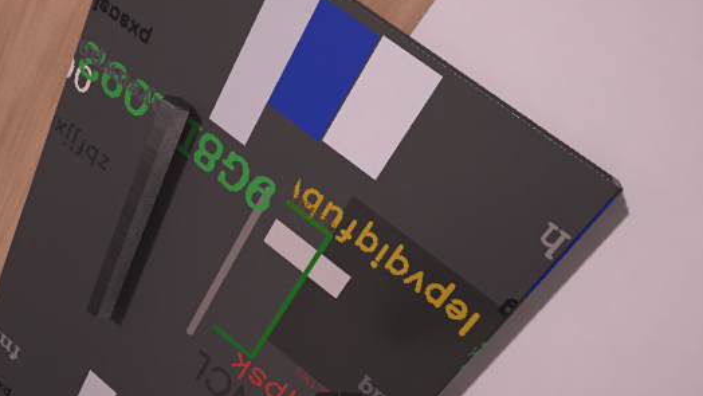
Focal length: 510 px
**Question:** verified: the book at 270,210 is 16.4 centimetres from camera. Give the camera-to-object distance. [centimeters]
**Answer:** 16.4 cm

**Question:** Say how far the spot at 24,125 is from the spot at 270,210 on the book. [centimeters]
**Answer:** 12 cm

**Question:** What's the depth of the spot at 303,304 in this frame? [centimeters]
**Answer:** 16.8 cm

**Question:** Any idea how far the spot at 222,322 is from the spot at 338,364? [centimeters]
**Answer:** 4.5 cm

